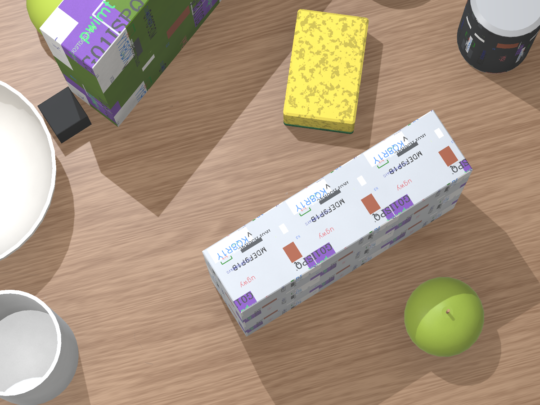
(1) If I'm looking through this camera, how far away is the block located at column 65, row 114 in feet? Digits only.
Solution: 4.8
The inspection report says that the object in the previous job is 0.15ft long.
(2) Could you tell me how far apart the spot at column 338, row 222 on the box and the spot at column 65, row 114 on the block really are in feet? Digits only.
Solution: 1
